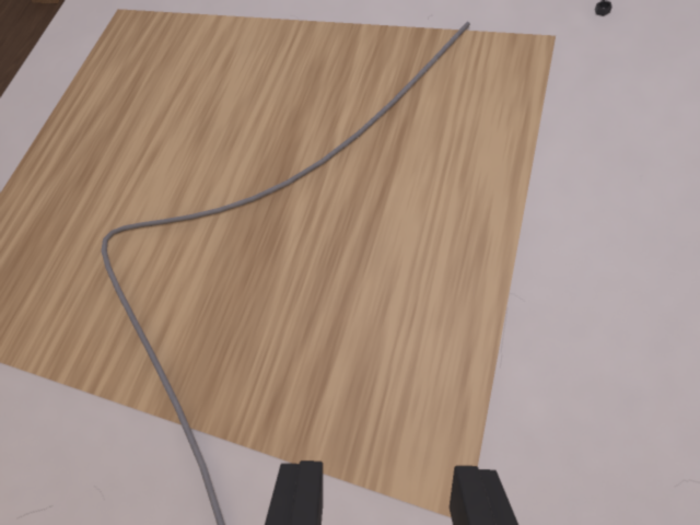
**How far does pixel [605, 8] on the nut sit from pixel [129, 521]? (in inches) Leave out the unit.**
17.9

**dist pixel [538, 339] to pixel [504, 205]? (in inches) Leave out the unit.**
3.4

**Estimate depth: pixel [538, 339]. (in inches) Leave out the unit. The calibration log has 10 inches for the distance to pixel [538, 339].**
10

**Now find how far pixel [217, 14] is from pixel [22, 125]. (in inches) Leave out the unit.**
7.6

